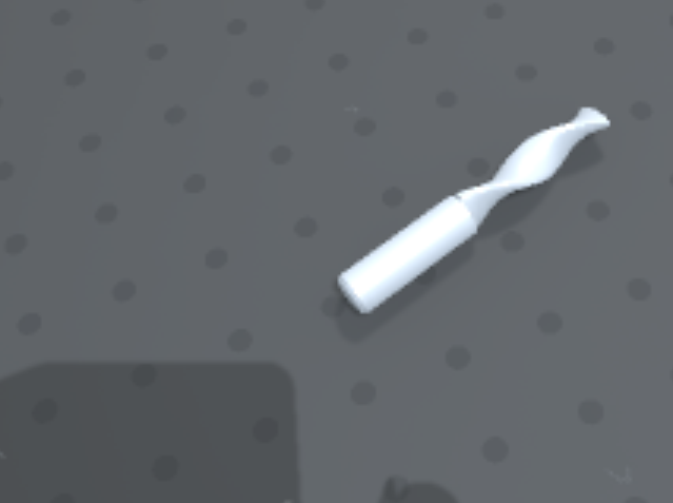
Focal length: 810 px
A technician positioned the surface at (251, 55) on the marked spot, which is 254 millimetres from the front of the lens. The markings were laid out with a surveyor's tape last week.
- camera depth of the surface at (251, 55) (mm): 254
